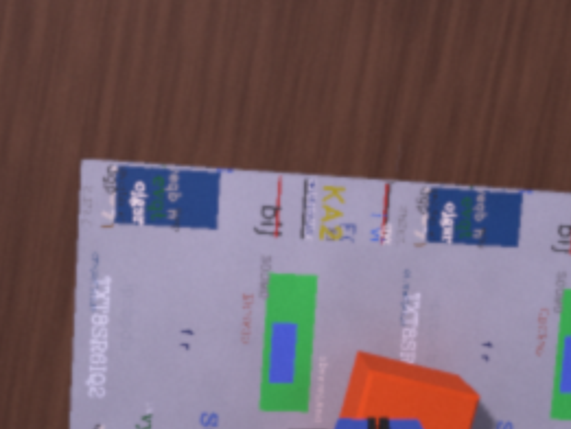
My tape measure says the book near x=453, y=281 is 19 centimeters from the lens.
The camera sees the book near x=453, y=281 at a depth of 19 centimeters.
